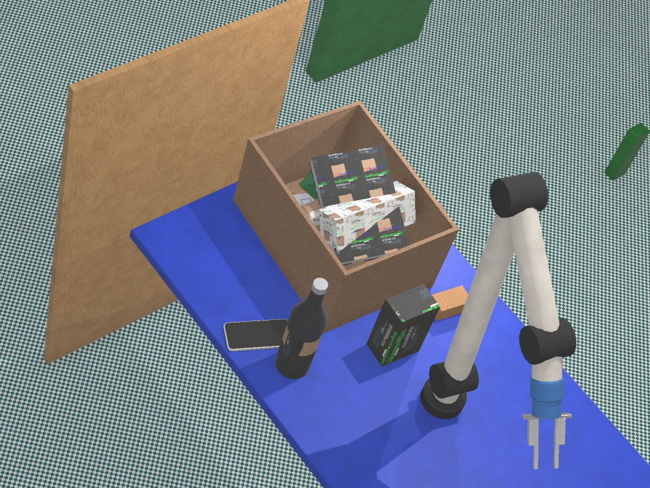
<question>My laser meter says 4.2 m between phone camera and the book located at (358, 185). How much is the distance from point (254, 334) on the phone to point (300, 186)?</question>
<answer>0.52 m.</answer>
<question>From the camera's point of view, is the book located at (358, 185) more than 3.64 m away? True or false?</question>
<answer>True.</answer>
